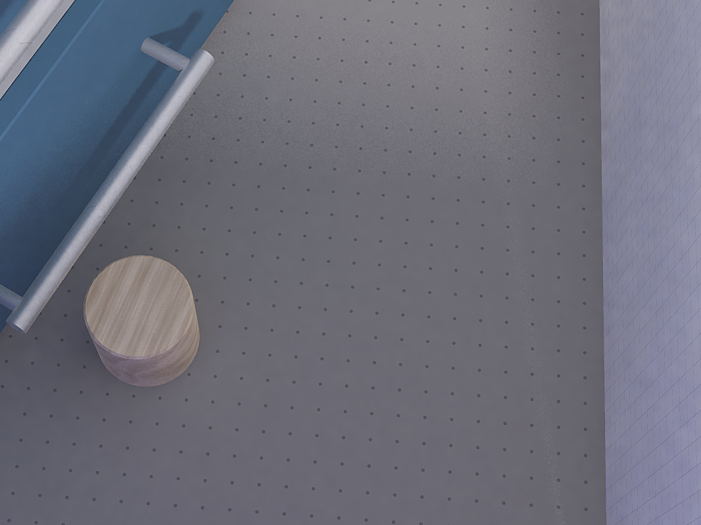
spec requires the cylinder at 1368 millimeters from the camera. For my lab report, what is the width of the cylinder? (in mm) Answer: 53 millimeters, roughly.
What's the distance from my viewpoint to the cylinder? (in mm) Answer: Its depth is about 648 millimeters.
